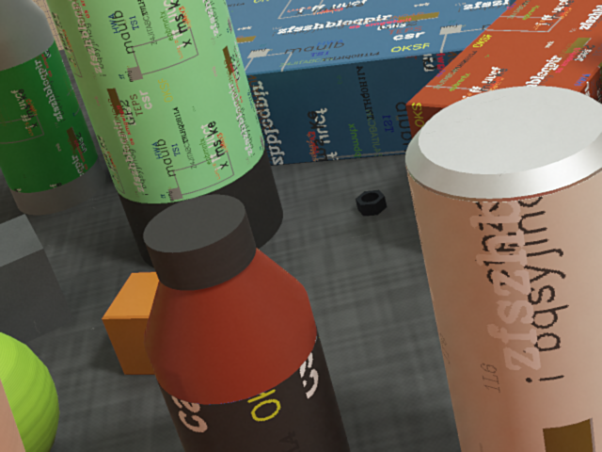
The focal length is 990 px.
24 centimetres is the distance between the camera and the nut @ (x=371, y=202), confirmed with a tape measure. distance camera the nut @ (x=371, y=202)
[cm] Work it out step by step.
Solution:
Distance = 24.0 cm (from the question)
So the depth is 24.0 cm.
